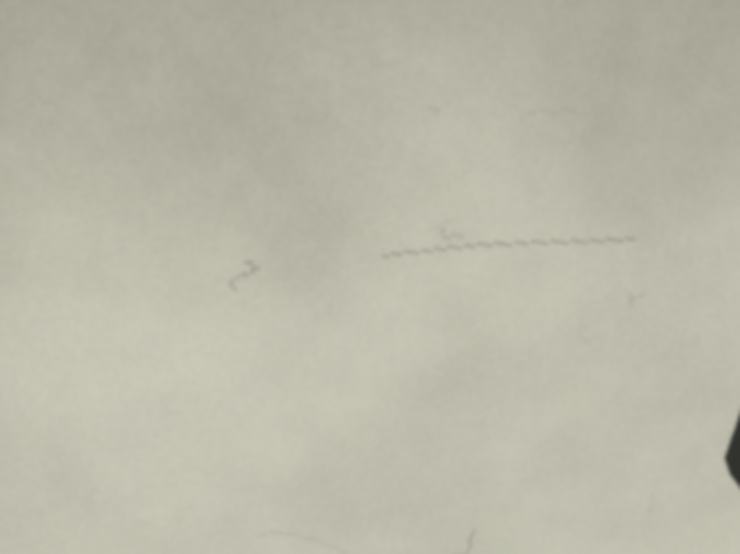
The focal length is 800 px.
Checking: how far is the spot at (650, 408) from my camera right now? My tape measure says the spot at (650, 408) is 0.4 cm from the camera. It looks closer to 15.2 cm, so I'd double-check that 0.4 cm.
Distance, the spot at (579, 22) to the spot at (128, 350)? ~7.9 cm
